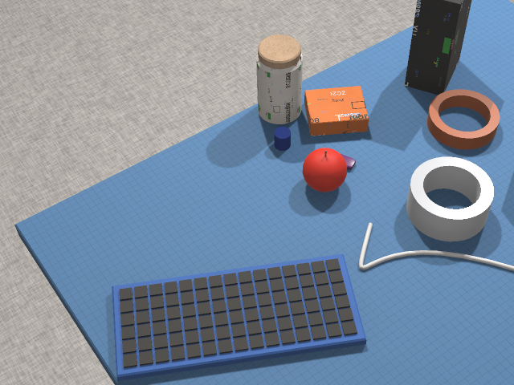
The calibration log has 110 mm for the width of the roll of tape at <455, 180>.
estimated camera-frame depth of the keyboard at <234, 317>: 1087 mm
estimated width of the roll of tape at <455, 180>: 110 mm
